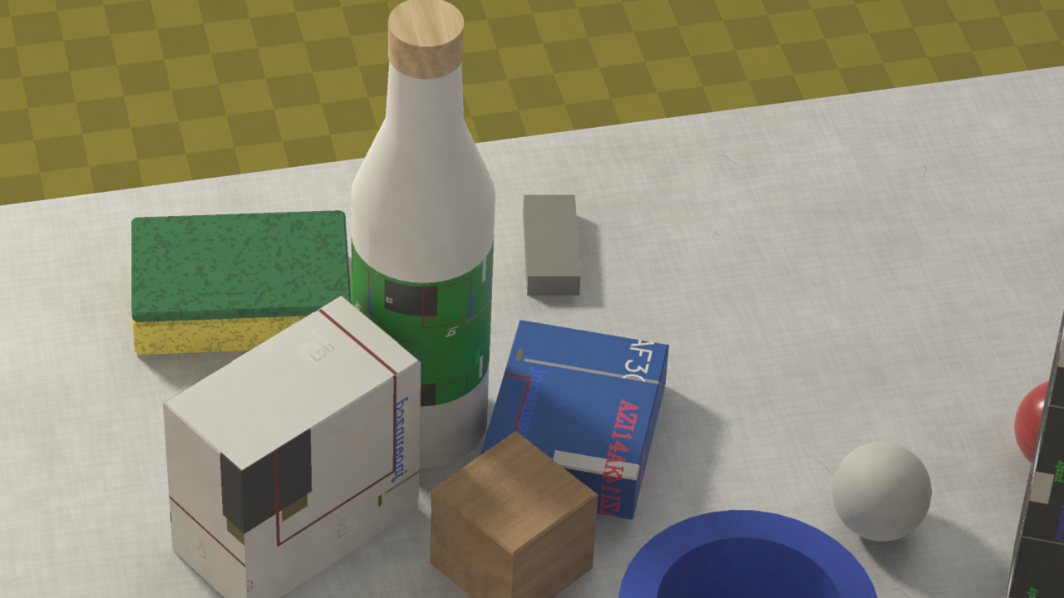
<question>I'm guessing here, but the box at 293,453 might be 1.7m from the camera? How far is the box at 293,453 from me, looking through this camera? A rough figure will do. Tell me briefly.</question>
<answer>Depth: 1.3m.</answer>
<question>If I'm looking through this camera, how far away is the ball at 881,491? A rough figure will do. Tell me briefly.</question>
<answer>The depth is 1.4m.</answer>
